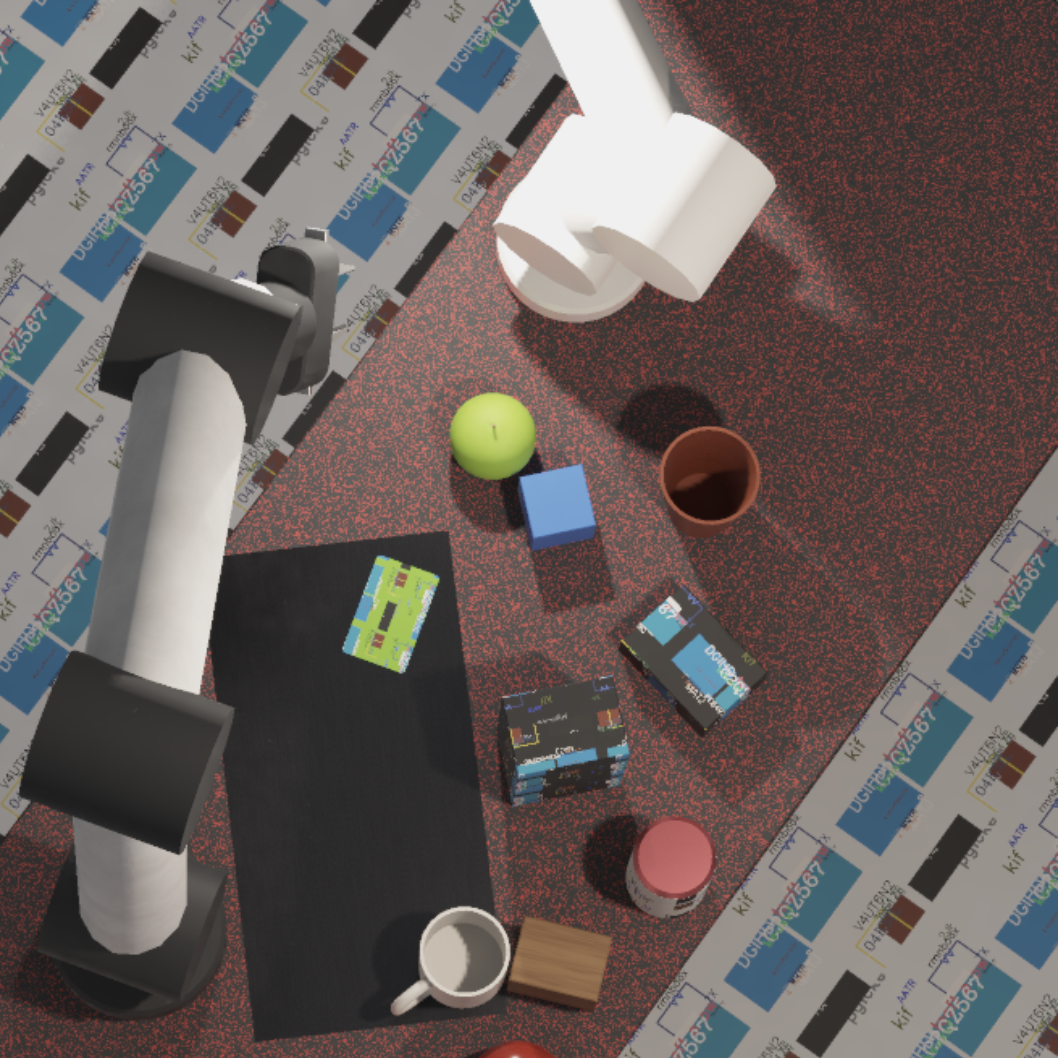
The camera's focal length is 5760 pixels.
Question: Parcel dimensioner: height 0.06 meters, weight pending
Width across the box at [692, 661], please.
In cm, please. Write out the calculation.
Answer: Depth ≈ 464.6 cm
Opposite edges: (650, 616), (735, 706)
Apparent span = √((735 − 650)² + (706 − 616)²) = 124 px
Real span = depth × apparent span / focal length = 464.6 × 124 / 5760 = 10.0 cm
